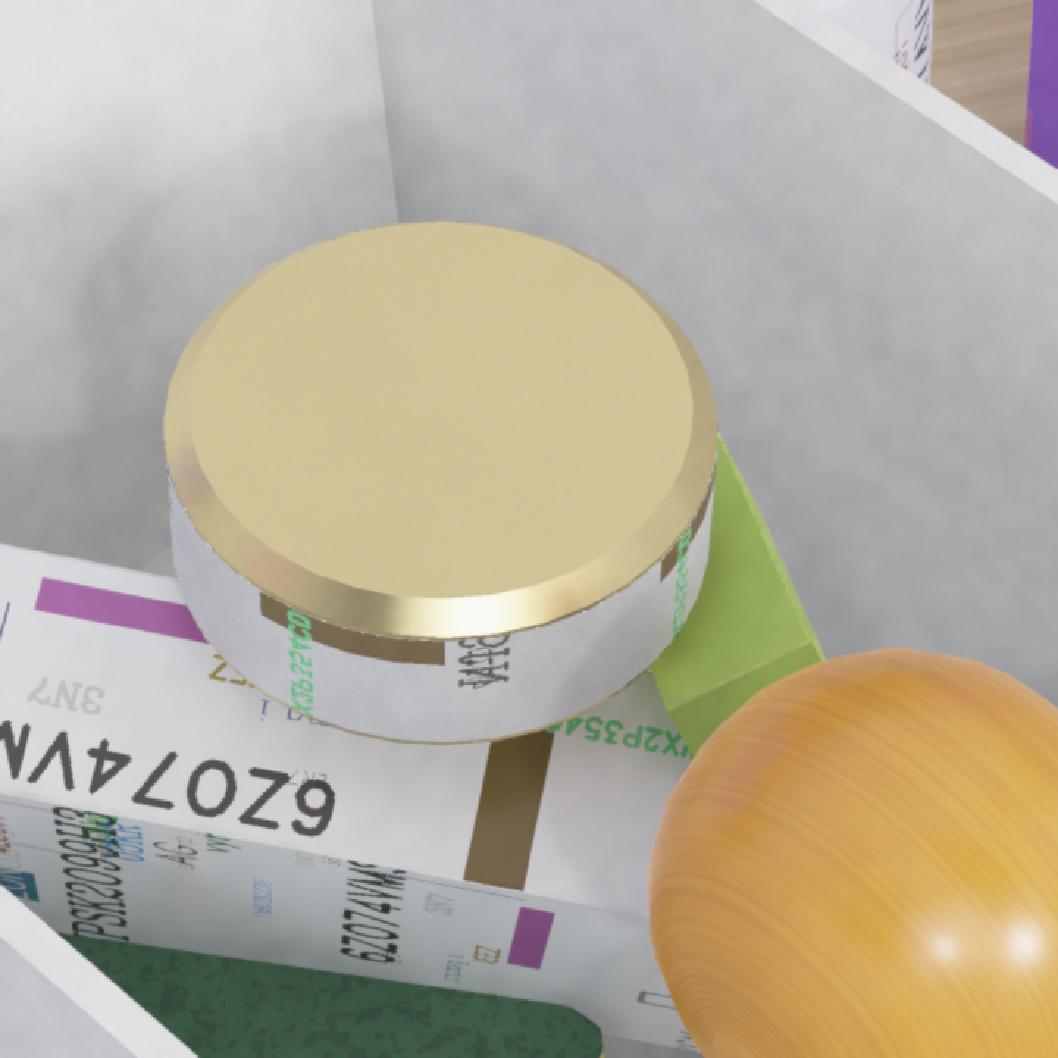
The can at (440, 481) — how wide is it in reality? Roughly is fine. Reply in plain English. Around 3 inches, I'd say.
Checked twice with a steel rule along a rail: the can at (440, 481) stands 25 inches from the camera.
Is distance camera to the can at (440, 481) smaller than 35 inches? yes
